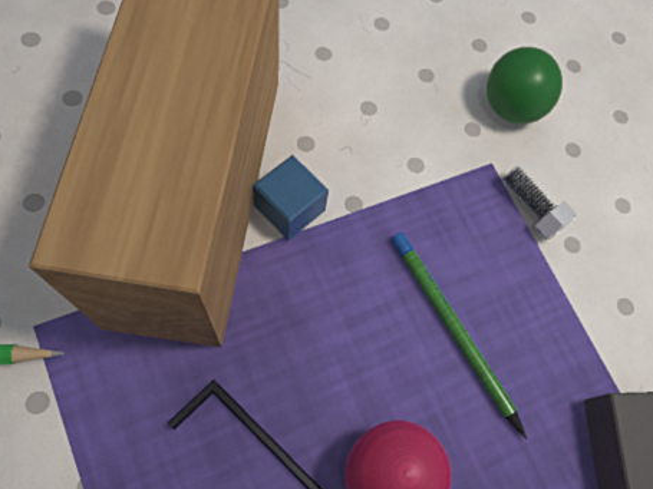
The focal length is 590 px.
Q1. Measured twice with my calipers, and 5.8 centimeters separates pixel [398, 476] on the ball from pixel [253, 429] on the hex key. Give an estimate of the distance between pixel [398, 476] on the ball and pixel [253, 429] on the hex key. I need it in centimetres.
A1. 5.8 centimeters

